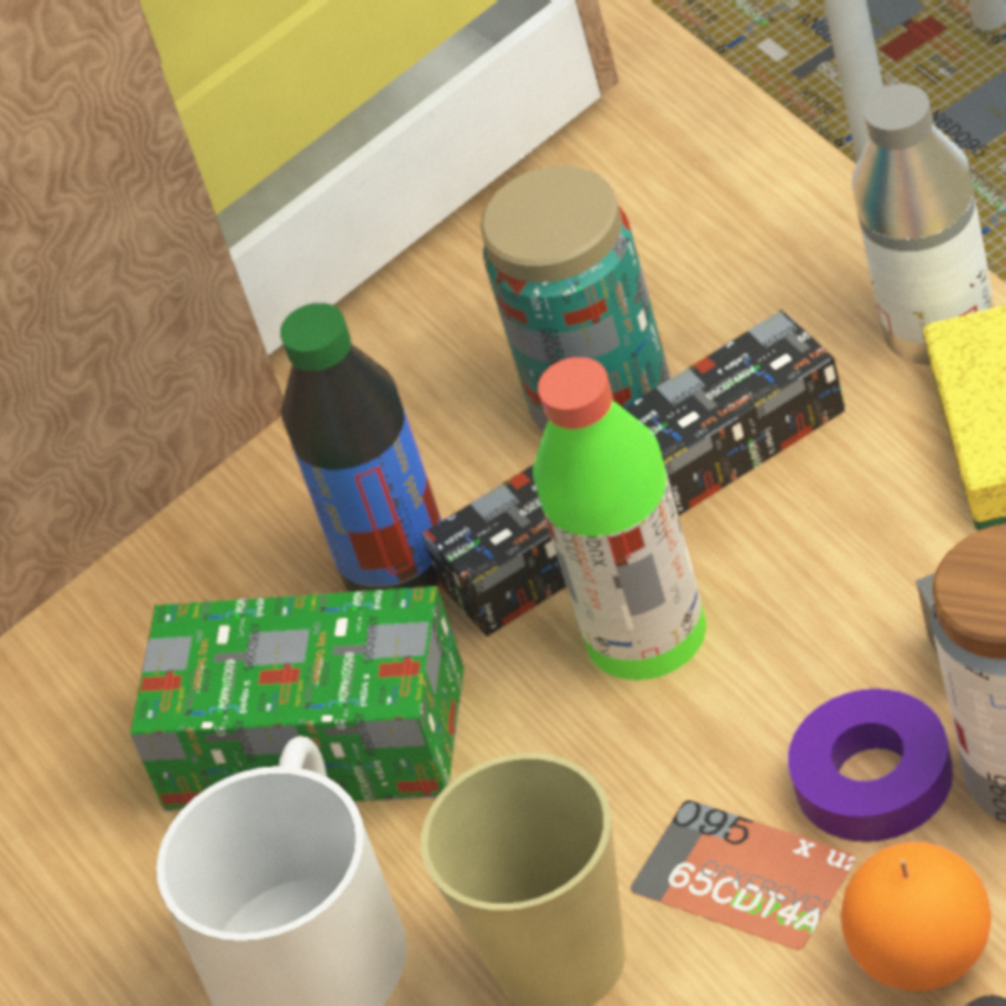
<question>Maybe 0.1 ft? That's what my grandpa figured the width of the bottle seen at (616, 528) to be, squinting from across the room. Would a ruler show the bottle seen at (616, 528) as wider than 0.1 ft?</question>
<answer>Yes</answer>
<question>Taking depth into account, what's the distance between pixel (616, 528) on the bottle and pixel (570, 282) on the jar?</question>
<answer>0.5 ft</answer>
